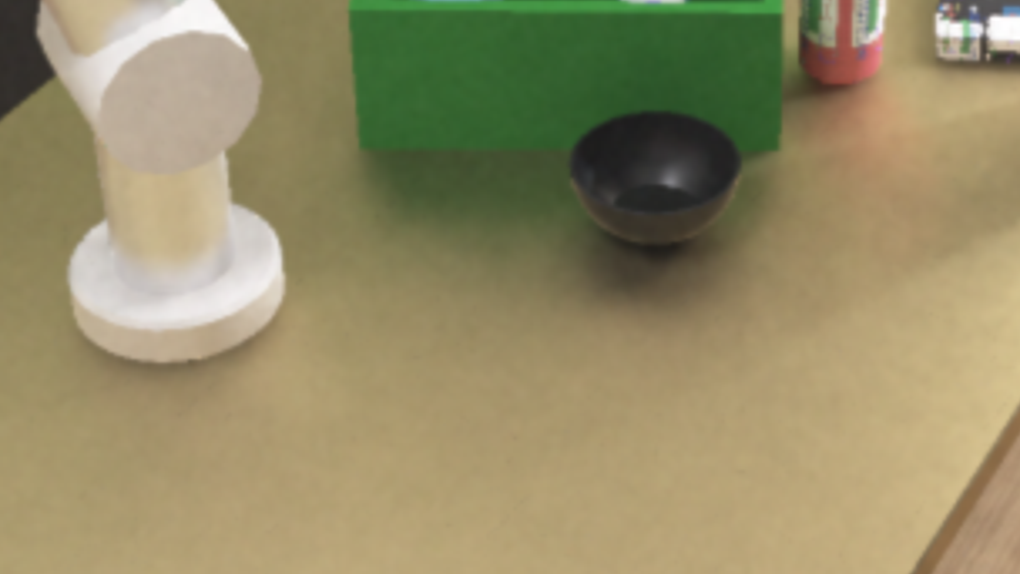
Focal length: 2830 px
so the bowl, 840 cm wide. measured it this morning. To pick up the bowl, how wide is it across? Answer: That 840 cm doesn't fit this picture. I'd estimate 11 cm.
